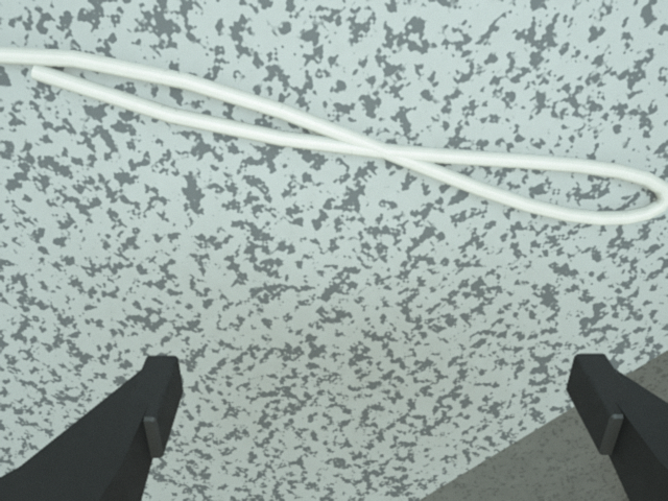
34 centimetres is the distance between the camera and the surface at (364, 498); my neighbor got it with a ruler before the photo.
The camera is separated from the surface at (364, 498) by 34 centimetres.
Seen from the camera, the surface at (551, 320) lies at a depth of 27.6 centimetres.
